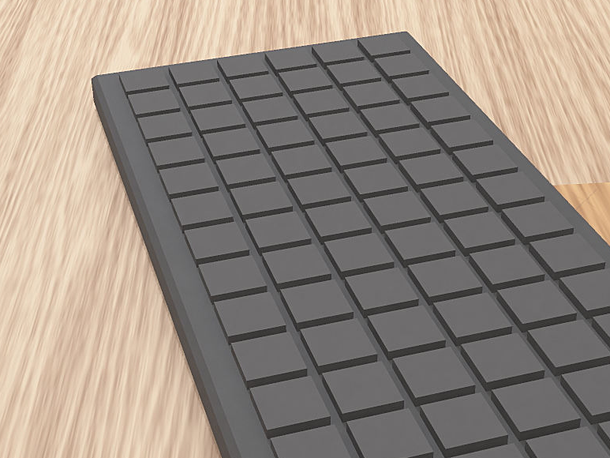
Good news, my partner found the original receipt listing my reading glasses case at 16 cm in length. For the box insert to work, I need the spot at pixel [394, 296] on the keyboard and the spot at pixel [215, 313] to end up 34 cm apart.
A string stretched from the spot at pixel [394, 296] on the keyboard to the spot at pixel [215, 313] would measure 5 cm.
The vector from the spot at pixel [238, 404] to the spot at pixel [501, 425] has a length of 6 cm.
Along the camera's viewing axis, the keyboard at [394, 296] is 34 cm out.
